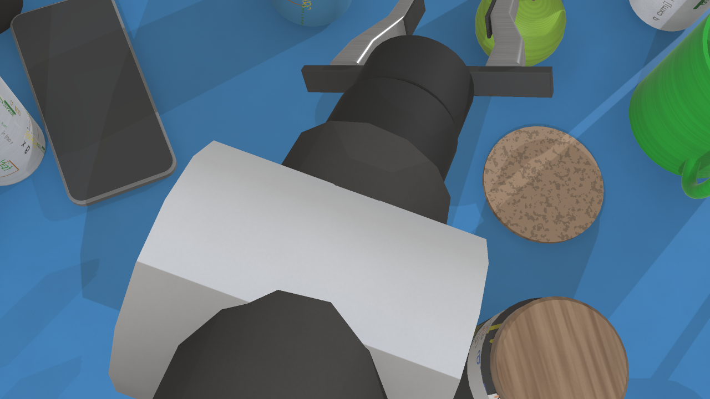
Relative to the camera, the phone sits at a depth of 50 centimetres.
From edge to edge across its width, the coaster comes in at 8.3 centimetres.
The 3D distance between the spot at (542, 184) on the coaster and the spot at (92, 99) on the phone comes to 30.6 centimetres.
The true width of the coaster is 8.3 centimetres.
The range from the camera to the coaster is 49.7 centimetres.
